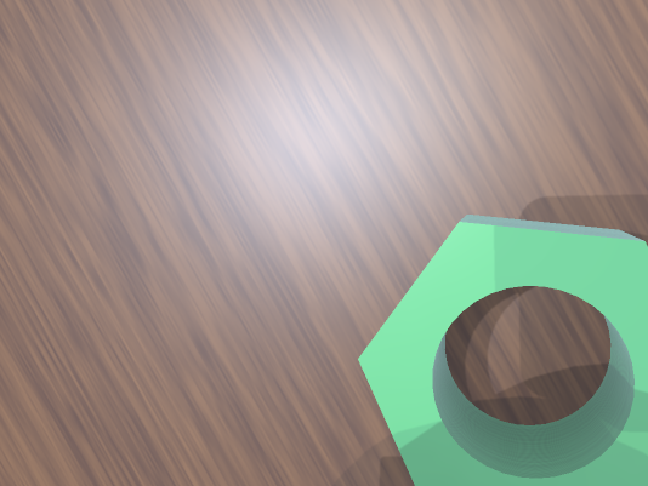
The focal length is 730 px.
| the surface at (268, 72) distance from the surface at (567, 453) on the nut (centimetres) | 7 |
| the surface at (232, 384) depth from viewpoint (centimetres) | 12 |
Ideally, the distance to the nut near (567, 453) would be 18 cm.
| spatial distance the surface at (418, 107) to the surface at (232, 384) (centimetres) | 5 |
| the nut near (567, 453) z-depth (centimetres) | 10 |
